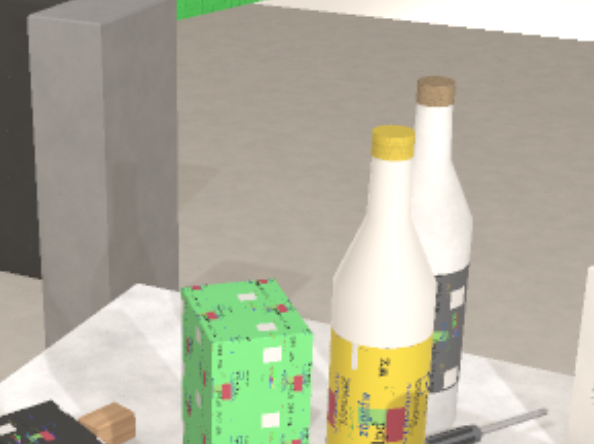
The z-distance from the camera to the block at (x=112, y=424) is 109 cm.
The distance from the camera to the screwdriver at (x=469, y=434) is 111 cm.
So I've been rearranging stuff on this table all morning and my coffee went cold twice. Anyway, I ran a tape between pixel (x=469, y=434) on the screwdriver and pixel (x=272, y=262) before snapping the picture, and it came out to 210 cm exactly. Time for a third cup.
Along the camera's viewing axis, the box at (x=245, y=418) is 92 cm out.
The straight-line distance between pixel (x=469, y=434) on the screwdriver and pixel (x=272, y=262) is 210 cm.
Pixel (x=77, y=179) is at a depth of 240 cm.
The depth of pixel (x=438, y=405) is 115 cm.
